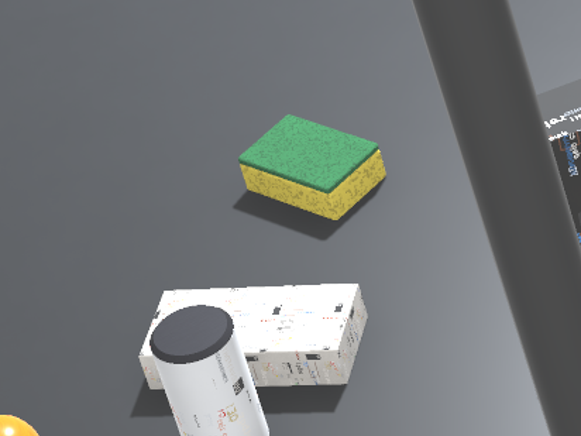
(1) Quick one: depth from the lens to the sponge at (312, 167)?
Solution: Around 248 cm.
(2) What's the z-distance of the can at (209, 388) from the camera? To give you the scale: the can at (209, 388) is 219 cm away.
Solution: That's 219 cm.
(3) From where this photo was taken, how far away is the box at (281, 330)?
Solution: It's 231 cm away.
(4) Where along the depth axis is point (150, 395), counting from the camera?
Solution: The camera is 234 cm from point (150, 395).
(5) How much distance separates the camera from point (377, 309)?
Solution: The depth is 236 cm.
